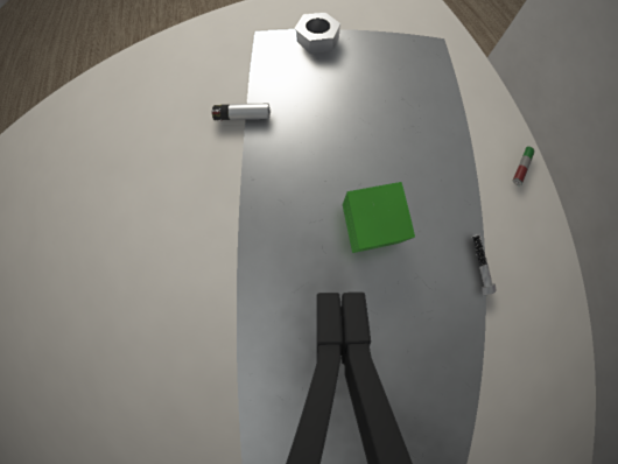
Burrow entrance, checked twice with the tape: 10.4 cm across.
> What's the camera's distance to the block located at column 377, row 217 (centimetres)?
approx. 19.4 cm
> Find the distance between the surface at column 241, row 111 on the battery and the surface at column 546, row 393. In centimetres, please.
approx. 39.9 cm
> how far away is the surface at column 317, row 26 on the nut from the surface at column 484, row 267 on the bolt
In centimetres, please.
approx. 27.4 cm
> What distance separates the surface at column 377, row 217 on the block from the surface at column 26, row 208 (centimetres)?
approx. 38.5 cm
